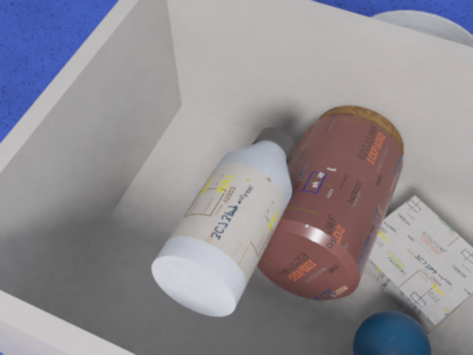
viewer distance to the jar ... 16 inches.
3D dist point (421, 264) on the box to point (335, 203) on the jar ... 4.5 inches.
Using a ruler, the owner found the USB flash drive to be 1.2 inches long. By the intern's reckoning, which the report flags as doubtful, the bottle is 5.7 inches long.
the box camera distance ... 18.4 inches.
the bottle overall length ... 5.6 inches.
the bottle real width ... 2.1 inches.
